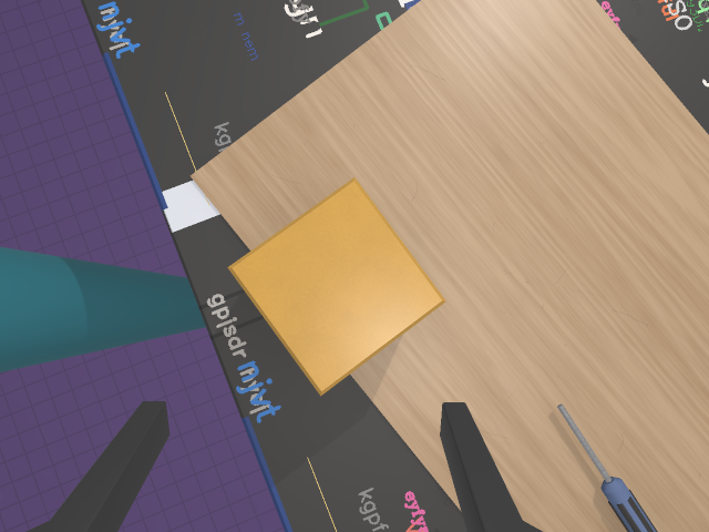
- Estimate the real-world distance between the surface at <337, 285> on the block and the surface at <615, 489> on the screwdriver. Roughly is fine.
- 18 centimetres
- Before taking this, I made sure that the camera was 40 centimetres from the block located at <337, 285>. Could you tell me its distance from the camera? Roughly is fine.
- 40 centimetres
